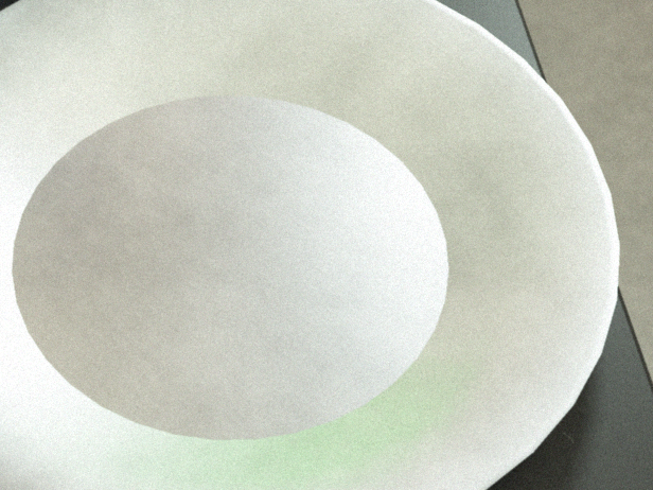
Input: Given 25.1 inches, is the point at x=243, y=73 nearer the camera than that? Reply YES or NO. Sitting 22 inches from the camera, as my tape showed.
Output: YES
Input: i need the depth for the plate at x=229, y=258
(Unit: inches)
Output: approximately 20.5 inches
